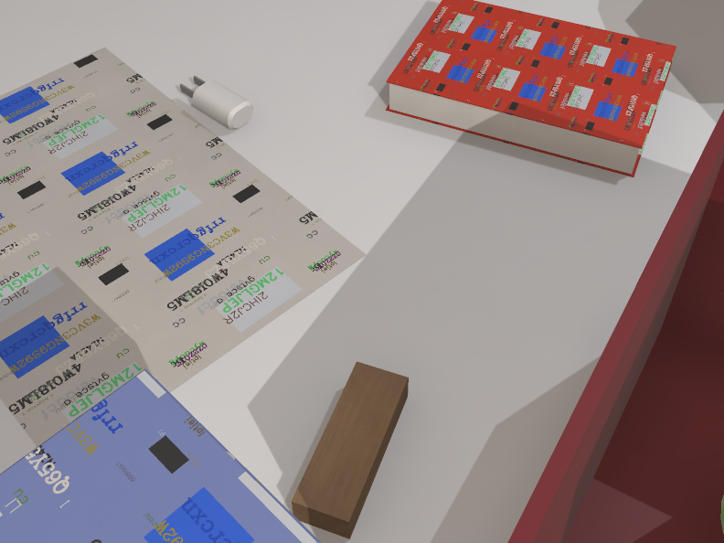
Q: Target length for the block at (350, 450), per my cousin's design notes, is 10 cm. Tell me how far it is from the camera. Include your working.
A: Real span ≈ 8.5 cm
Endpoints: (317, 527), (381, 369)
Apparent span = √((381 − 317)² + (527 − 369)²) = 170 px
Focal length ≈ 900 px
Depth = focal length × real span / apparent span = 900 × 8.5 / 170 = 45.0 cm
